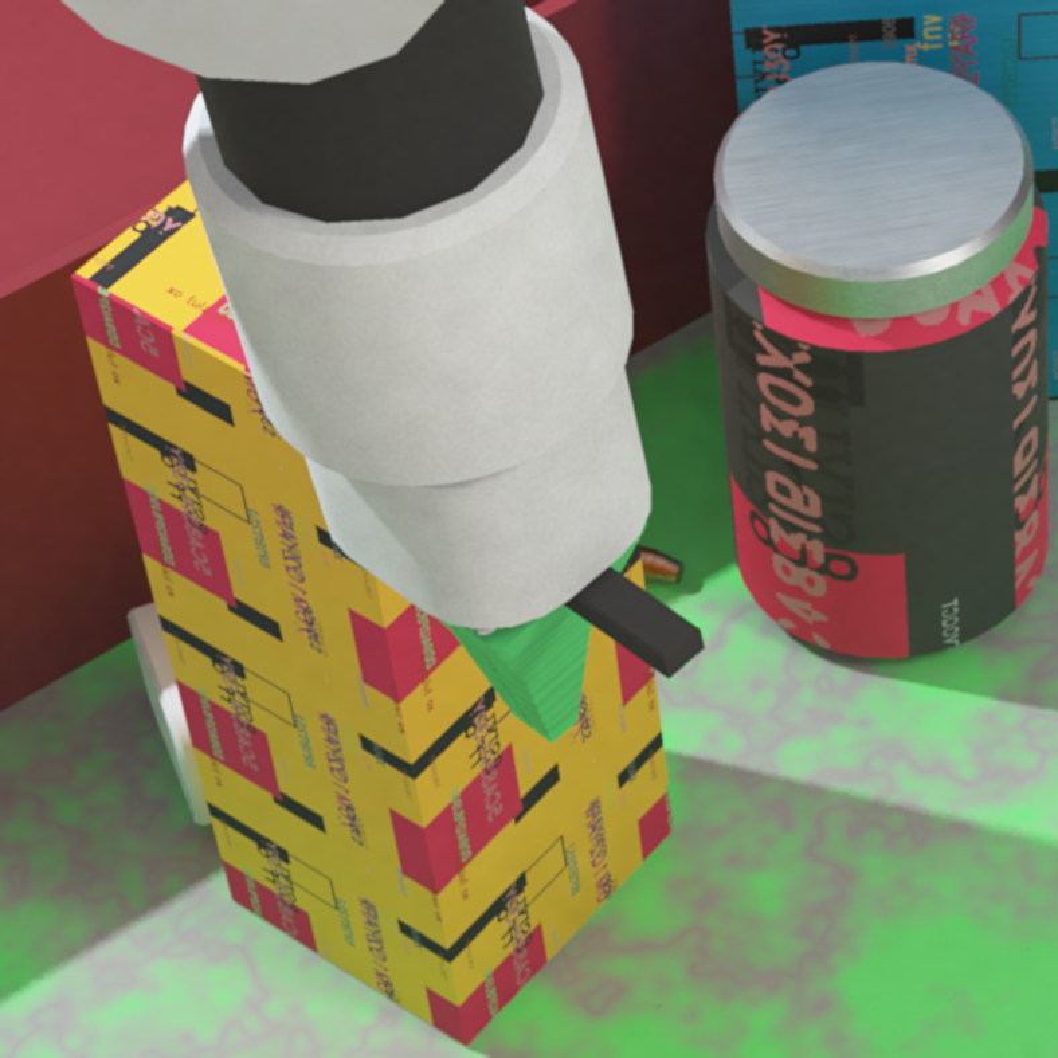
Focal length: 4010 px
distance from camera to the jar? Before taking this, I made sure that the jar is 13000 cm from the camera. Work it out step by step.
13000 cm can't be right, so I'll go by the picture.
Actual span ≈ 7.4 cm
Edge pixels: (717, 362), (1048, 357)
Span in pixels = √((1048 - 717)² + (362 - 357)²) = 331 px
Depth = focal length × actual span / span in pixels = 4010 × 7.4 / 331 = 89.6 cm
